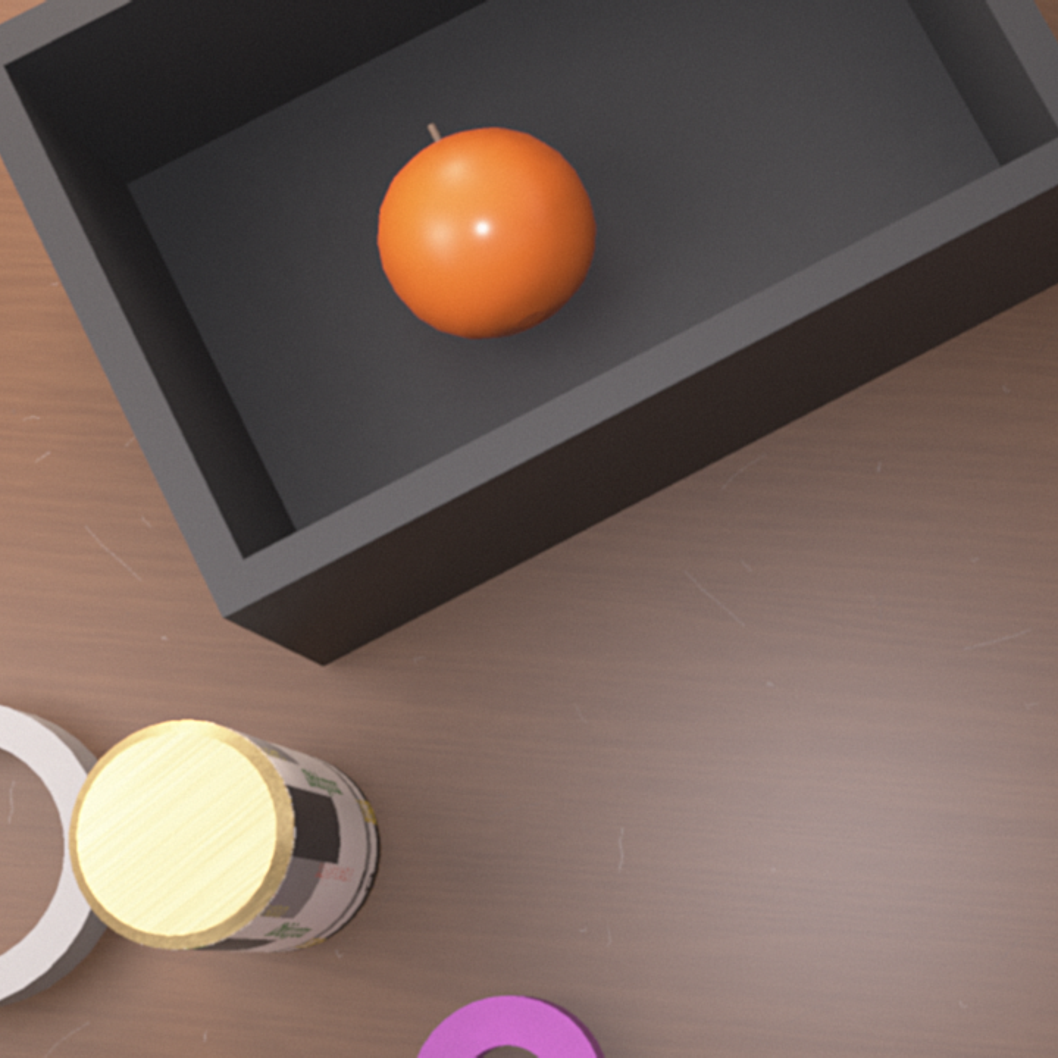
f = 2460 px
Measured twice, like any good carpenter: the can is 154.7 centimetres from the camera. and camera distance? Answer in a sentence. It's 154.7 centimetres away.
